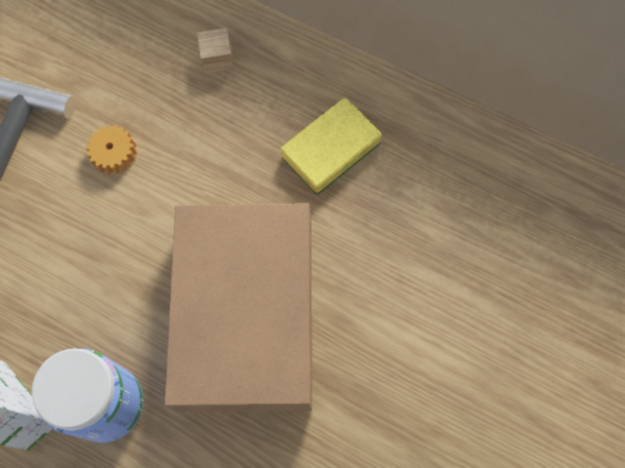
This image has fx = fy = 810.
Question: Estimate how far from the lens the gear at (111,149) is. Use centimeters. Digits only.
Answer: 91.4

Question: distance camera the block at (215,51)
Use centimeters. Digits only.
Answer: 93.3

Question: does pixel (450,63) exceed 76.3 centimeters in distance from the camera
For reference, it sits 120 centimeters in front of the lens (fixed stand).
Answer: Yep

